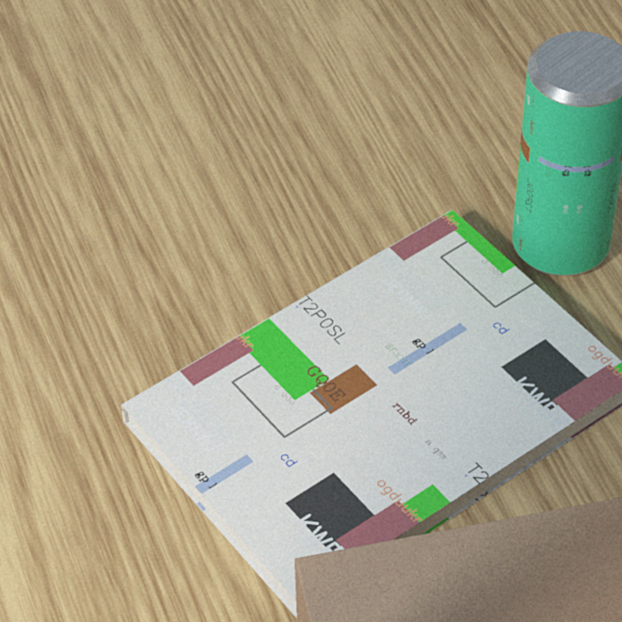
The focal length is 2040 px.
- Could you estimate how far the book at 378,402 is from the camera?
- About 102.7 cm.
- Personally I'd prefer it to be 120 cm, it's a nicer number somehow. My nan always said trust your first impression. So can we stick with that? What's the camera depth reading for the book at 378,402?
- About 102.7 cm.
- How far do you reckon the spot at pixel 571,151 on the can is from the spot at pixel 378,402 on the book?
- About 15.8 cm.
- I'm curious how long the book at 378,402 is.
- About 21.8 cm.
